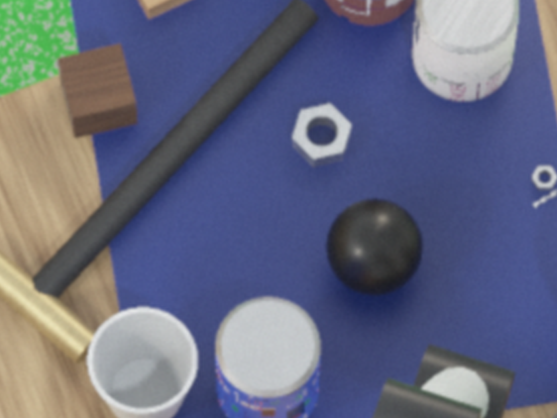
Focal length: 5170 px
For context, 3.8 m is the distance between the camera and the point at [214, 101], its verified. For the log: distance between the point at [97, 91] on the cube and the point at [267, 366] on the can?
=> 0.27 m.
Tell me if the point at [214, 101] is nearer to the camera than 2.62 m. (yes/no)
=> No.
